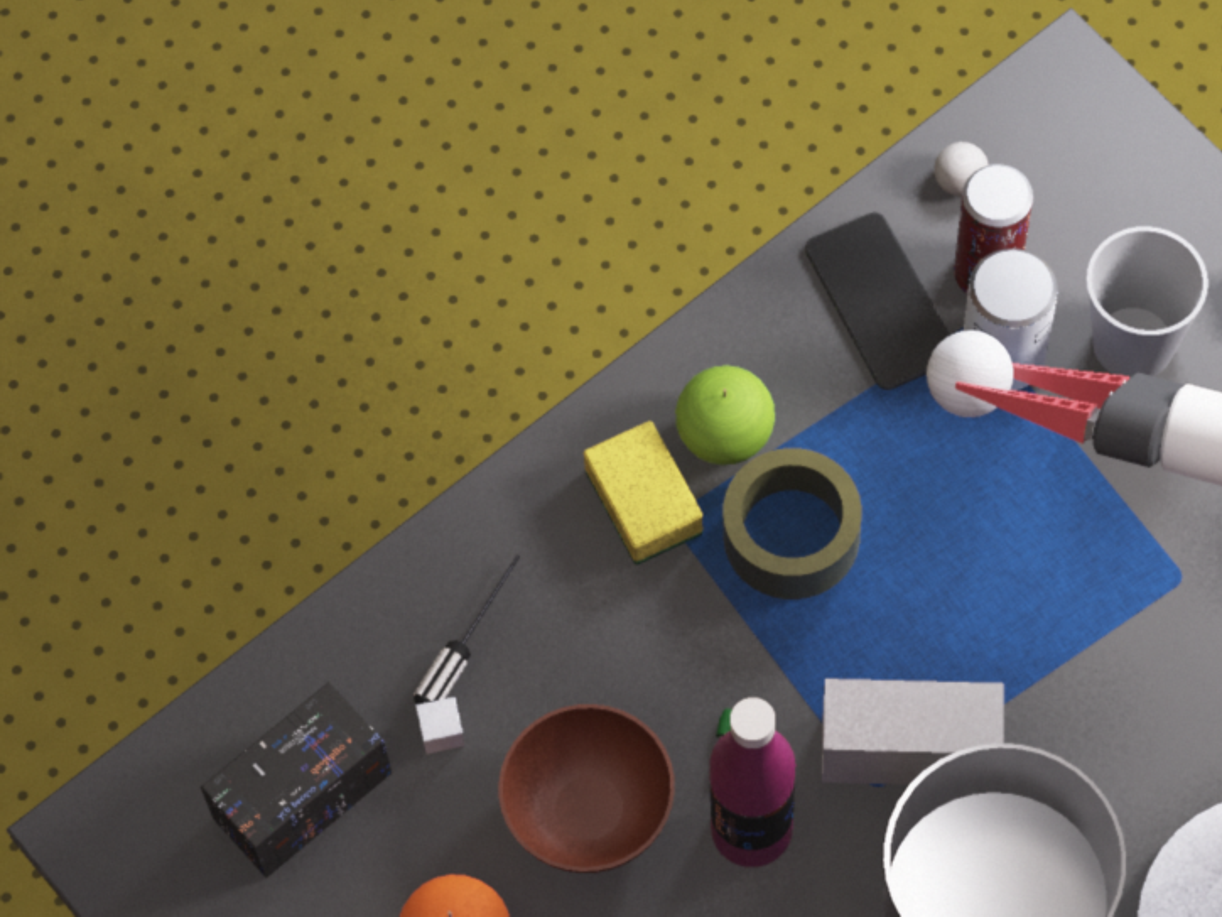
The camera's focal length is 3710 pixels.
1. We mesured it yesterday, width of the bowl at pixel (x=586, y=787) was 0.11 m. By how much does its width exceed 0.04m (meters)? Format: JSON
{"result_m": 0.07}
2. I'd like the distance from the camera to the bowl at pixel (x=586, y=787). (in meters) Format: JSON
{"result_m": 2.38}
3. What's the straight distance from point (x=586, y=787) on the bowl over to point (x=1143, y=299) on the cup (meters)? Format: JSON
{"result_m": 0.51}
